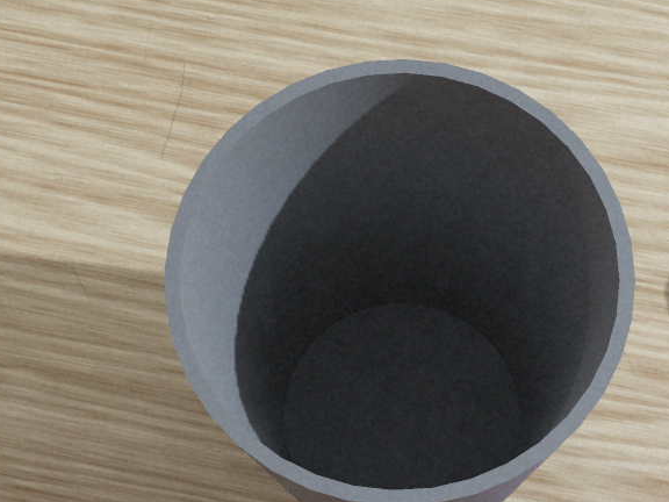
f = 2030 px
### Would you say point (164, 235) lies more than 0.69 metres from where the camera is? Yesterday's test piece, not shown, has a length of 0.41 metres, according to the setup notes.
No.

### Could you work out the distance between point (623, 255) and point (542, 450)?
0.042 metres.

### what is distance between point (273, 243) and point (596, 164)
0.081 metres.

